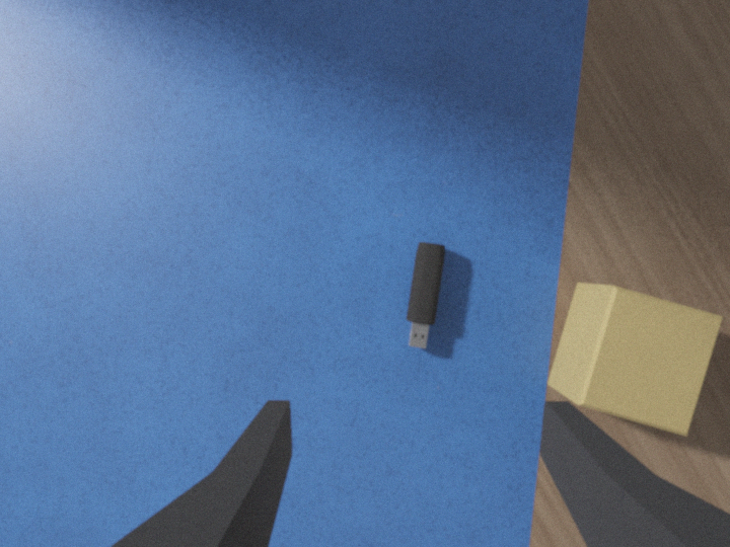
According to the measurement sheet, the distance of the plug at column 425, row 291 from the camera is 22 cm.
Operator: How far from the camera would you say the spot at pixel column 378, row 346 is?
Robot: Depth: 23.4 cm.
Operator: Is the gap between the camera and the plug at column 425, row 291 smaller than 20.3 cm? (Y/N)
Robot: N
